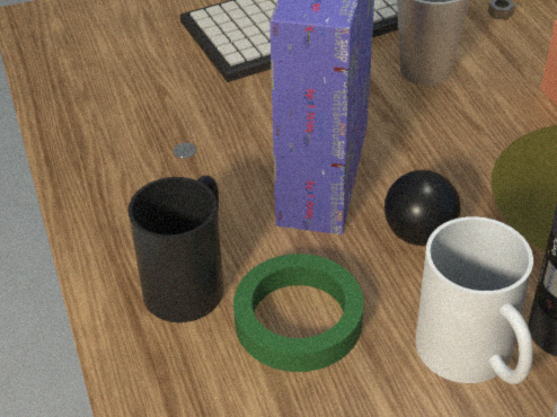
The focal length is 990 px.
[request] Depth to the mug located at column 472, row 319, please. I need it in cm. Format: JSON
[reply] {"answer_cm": 72}
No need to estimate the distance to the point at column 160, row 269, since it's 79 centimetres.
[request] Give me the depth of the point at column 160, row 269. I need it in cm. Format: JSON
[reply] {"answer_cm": 79}
